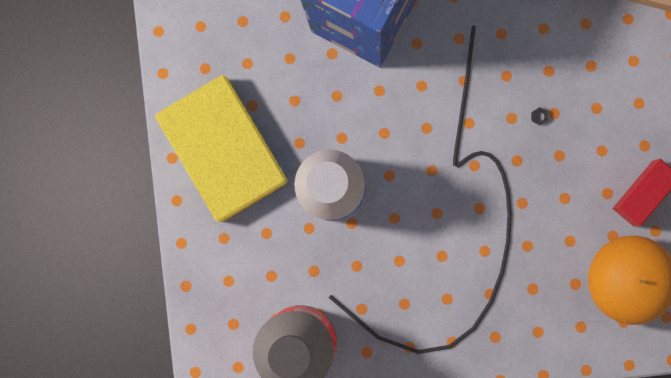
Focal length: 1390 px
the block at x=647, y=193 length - 5.5 cm.
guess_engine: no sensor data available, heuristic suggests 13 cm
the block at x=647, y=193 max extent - 5.5 cm.
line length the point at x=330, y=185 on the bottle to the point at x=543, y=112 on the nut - 22.7 cm.
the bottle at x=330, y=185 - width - 5.2 cm.
